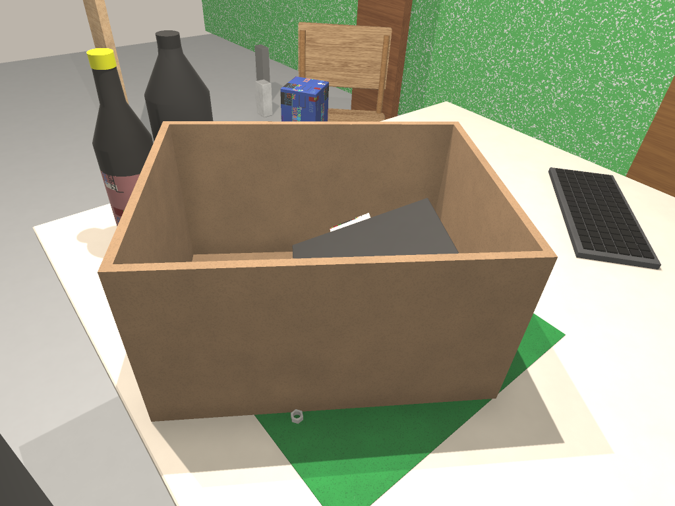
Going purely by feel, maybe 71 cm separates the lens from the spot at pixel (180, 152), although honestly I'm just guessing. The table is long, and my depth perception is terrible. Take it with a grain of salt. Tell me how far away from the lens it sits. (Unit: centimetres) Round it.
Roughly 64 cm

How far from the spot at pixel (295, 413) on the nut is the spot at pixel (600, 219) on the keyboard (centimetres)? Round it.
Roughly 66 cm

